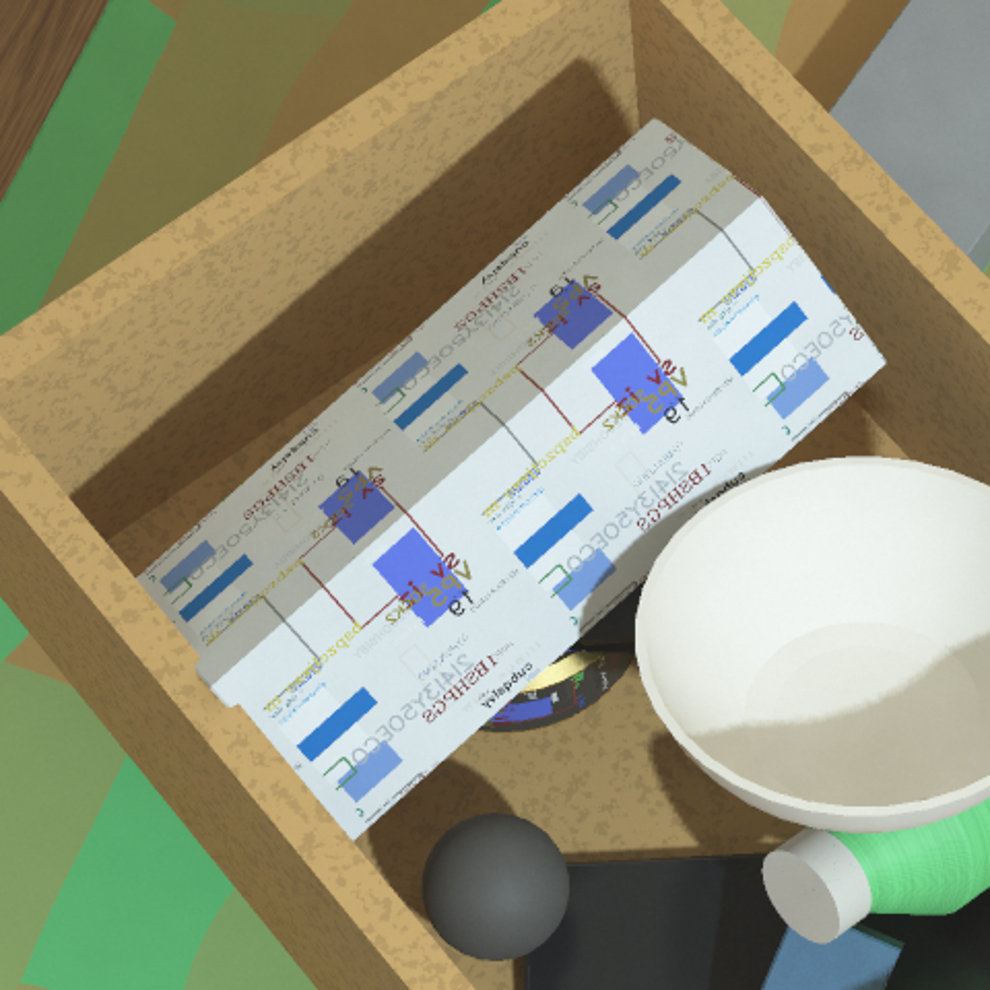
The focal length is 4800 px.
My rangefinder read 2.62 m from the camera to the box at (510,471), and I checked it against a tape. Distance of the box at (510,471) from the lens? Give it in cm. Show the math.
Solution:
Distance from the camera = 262.0 cm (from the question)
There's nothing to calculate: the depth is 262.0 cm.
